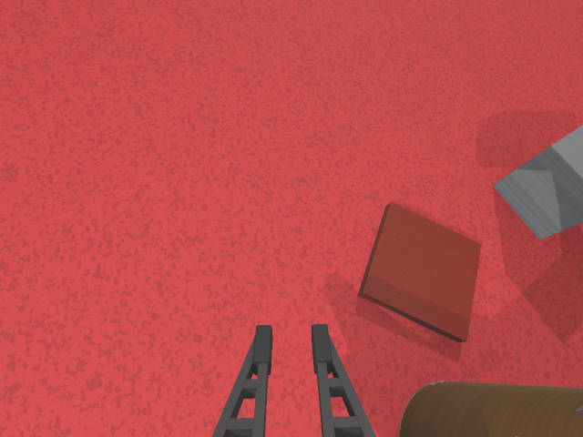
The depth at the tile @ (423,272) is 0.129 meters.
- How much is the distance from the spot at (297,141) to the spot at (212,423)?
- 0.11 meters
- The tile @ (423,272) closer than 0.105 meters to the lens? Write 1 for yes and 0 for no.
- 0
